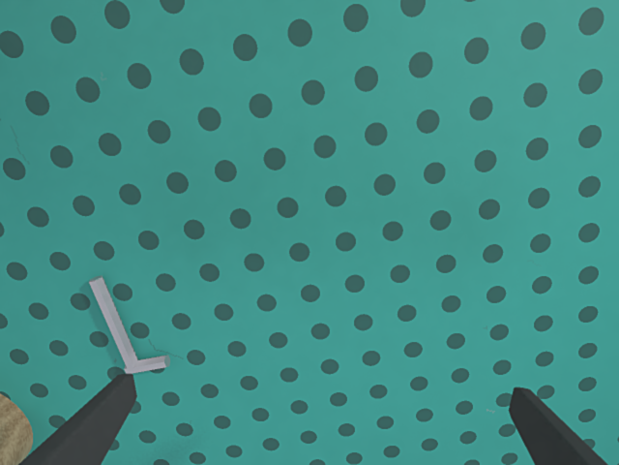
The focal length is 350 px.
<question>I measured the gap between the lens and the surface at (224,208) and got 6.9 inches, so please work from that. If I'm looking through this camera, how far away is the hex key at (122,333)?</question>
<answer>Approximately 7.5 inches.</answer>
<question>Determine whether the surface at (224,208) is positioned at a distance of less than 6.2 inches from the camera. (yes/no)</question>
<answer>No.</answer>
